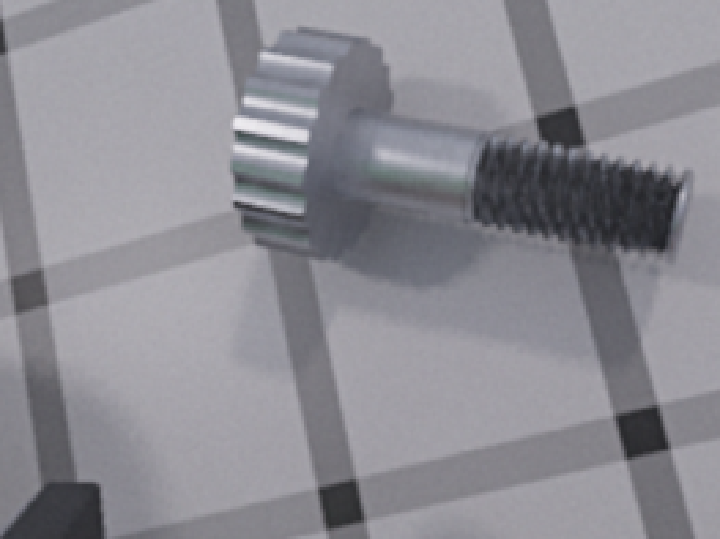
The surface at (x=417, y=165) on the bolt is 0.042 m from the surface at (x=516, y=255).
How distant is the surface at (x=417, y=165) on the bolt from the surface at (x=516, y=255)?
0.042 m
